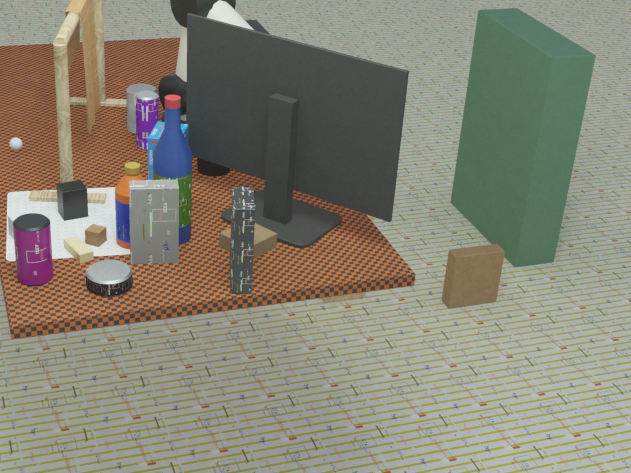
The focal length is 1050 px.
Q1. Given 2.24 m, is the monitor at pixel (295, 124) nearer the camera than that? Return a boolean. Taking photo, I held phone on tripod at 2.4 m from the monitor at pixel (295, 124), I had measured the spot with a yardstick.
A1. false

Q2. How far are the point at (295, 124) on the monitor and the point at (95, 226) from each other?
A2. 0.51 m

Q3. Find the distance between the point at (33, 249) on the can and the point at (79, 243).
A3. 0.18 m

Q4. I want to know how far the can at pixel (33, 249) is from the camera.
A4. 2.17 m

